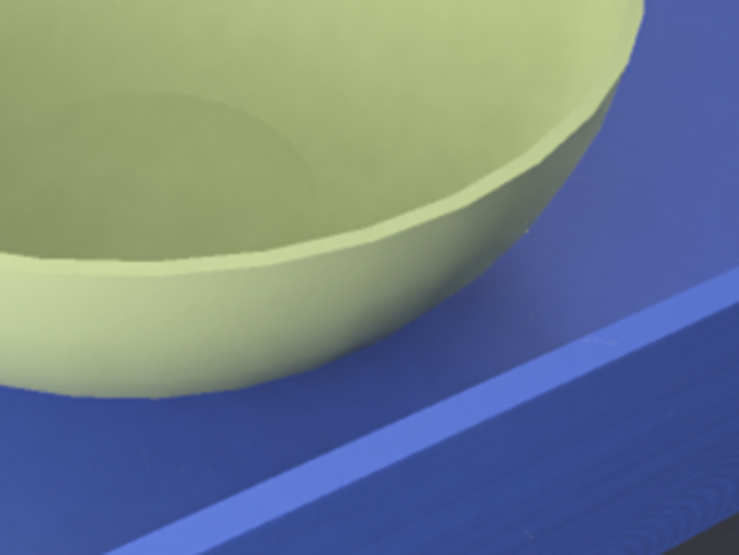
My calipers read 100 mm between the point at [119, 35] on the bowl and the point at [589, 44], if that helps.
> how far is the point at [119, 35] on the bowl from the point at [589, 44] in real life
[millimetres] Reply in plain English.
It comes to 100 mm.
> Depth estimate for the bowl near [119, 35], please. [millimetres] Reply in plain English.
The depth is 284 mm.
